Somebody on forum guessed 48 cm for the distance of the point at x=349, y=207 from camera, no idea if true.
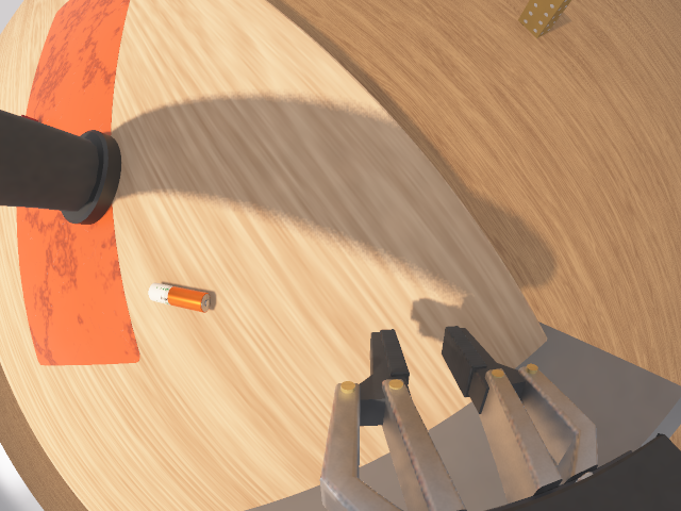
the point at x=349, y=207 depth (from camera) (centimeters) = 19
